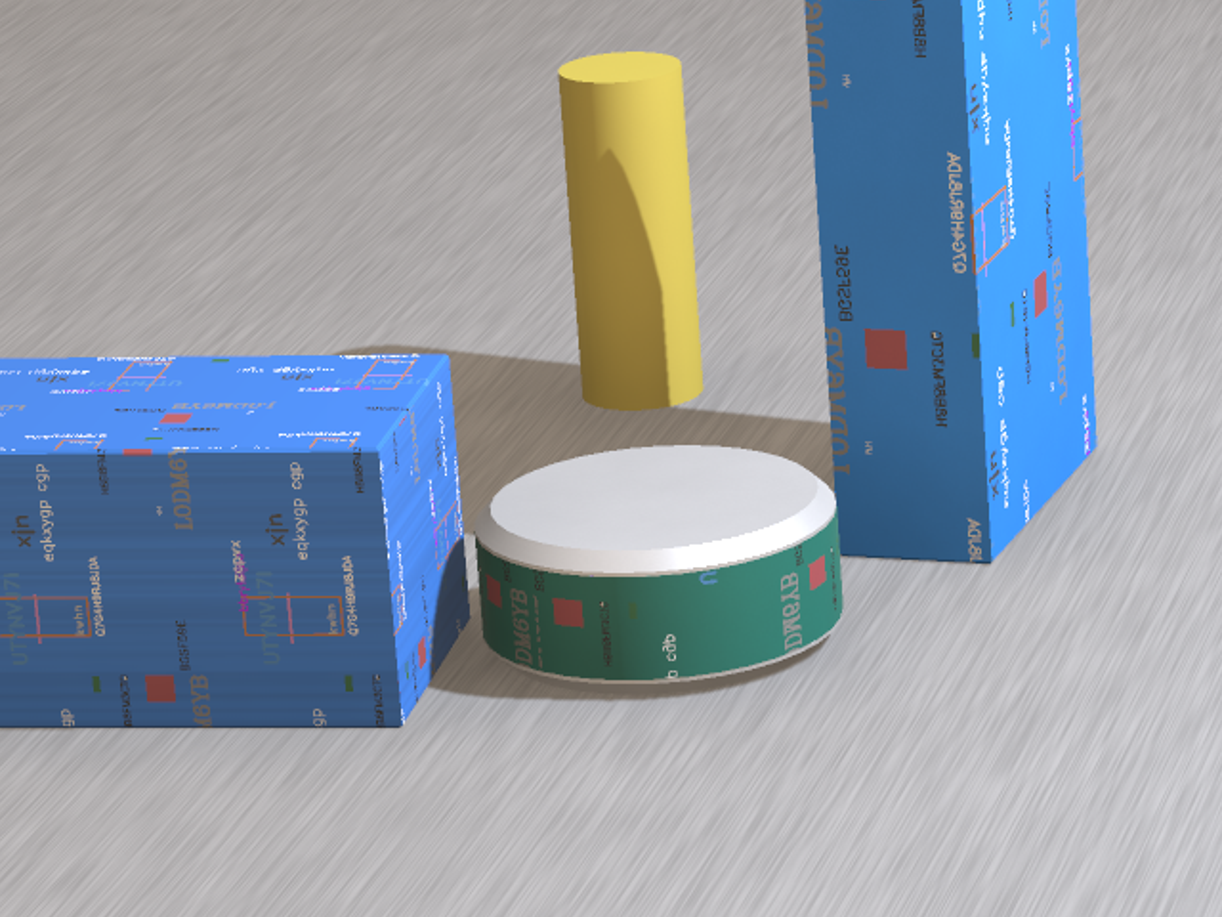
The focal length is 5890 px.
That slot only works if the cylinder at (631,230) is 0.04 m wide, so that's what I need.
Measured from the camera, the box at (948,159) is 1.4 m away.
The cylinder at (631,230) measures 0.03 m across.
